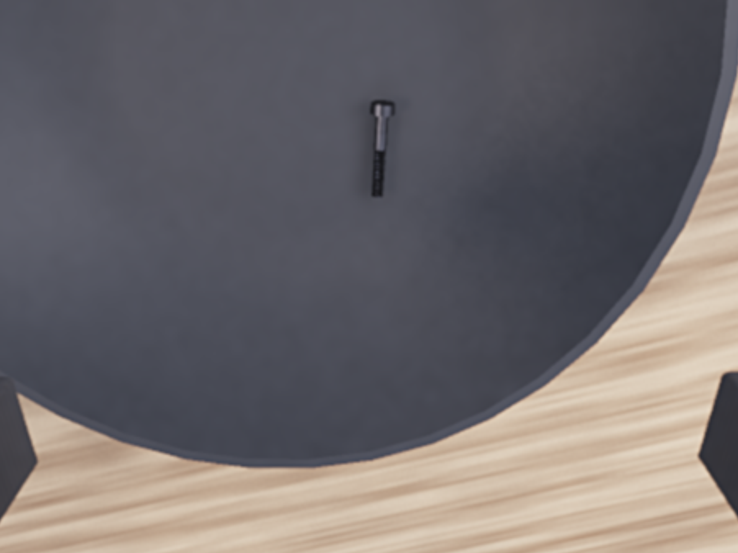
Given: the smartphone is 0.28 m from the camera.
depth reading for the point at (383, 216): 0.16 m.
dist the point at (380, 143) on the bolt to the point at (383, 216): 0.02 m.
